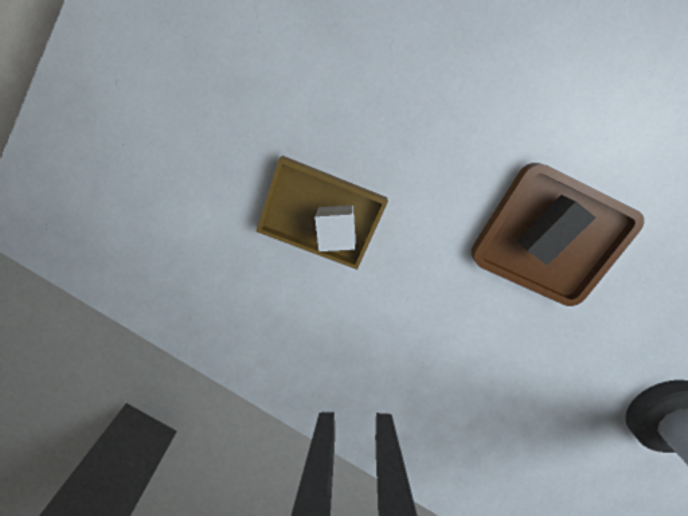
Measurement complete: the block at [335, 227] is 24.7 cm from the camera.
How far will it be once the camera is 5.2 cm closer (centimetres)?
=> Going by the figure you gave, it's 19.5 cm.
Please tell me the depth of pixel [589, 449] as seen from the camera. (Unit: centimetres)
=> The camera sees pixel [589, 449] at a depth of 34.7 cm.
